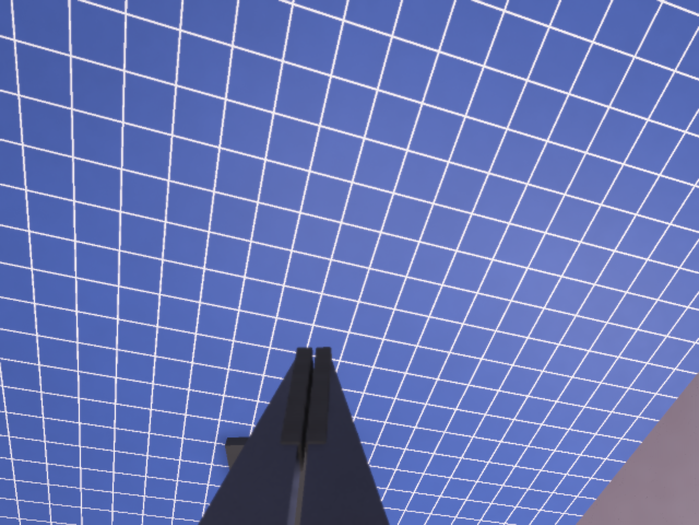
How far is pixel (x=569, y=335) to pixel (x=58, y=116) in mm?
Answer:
324mm
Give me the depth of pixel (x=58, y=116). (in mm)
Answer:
186mm
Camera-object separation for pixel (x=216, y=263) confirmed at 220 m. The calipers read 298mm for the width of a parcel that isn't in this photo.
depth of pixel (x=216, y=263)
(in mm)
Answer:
Roughly 222mm. The 220 m figure must have the wrong number or unit.
